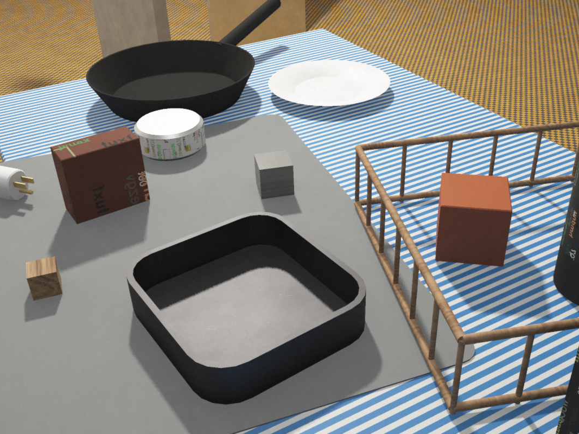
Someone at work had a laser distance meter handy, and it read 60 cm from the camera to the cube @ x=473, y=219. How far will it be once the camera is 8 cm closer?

52 cm.

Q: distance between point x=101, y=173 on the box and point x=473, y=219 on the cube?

Around 37.5 cm.

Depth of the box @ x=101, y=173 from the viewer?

Around 69.9 cm.

